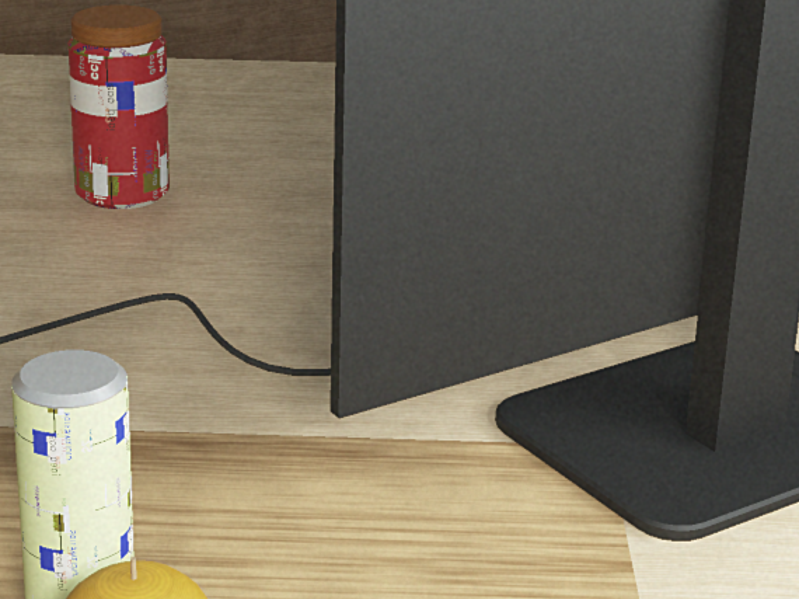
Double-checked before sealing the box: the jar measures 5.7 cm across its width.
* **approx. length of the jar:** 12.2 cm
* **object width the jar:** 5.7 cm
